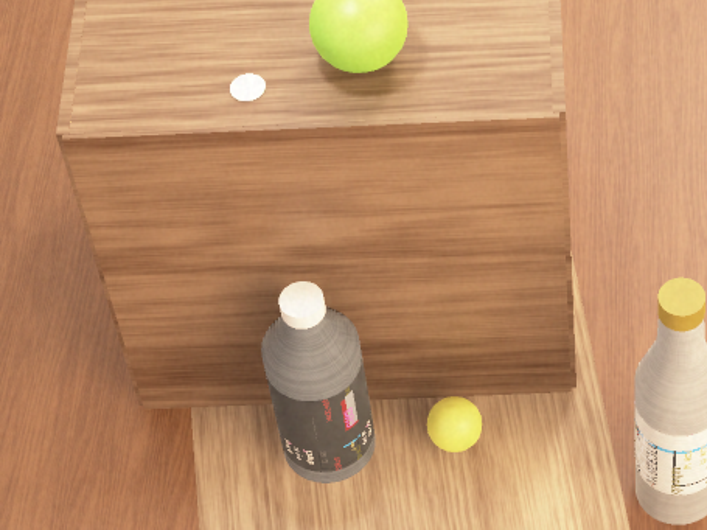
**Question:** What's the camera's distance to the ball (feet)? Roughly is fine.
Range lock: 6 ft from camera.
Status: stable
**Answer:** 6 ft

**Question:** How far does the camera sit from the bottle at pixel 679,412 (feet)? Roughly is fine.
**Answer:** around 6 ft

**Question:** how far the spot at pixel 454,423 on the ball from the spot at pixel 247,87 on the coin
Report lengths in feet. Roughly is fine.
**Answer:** around 1 ft

